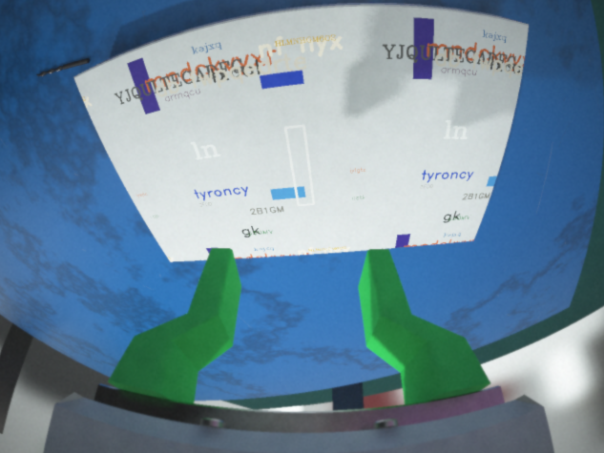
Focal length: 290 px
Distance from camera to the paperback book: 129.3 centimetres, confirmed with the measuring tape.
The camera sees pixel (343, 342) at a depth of 39.5 centimetres.
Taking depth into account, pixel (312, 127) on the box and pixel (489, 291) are 31 centimetres apart.
